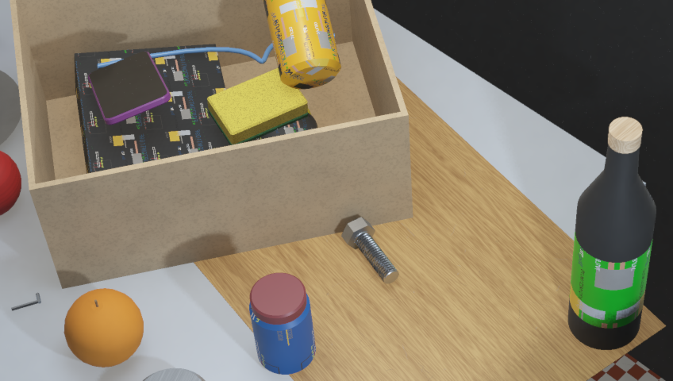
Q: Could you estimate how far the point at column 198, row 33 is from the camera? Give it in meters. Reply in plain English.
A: I'd estimate 1.87 m.
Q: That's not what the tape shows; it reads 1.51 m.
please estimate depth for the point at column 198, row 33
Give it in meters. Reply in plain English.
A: That's given as 1.51 m.
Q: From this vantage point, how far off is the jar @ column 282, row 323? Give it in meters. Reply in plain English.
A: Depth: 1.25 m.
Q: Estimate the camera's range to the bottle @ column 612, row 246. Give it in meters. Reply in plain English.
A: Depth: 1.2 m.
